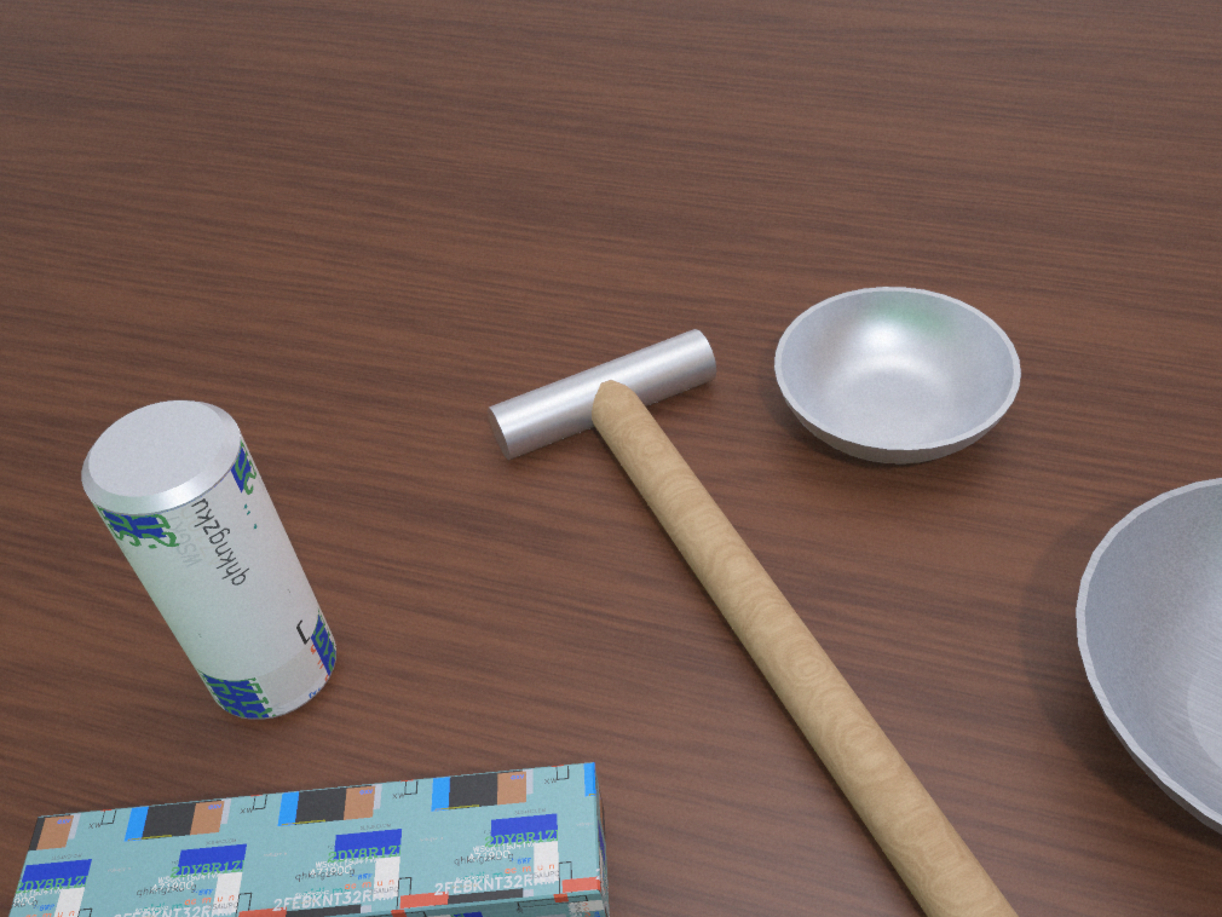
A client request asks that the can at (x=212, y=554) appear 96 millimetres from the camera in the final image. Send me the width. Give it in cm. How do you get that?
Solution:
Distance ≈ 43.1 cm
Endpoints: (152, 598), (280, 519)
Size in the image = √((280 - 152)² + (598 - 519)²) = 150 px
Focal length ≈ 1210 px
Physical size = distance × size in the image / focal length = 43.1 × 150 / 1210 = 5.3 cm
